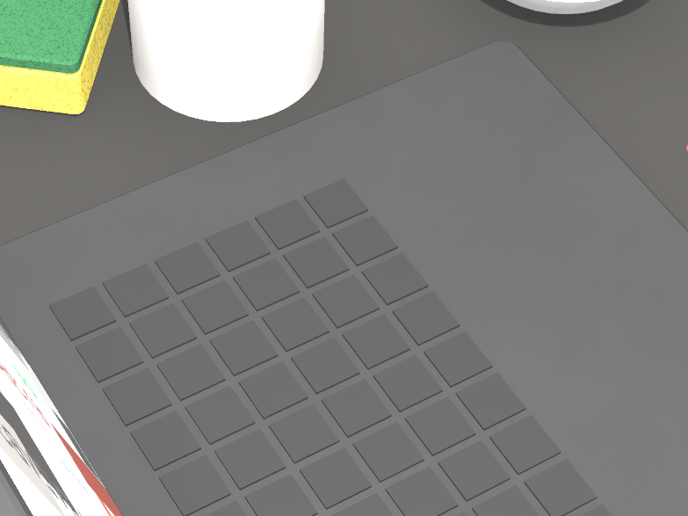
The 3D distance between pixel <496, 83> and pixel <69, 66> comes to 152 mm.
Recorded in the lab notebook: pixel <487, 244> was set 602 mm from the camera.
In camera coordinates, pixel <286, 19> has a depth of 622 mm.
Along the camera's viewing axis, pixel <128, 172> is 633 mm out.
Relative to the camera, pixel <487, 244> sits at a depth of 602 mm.
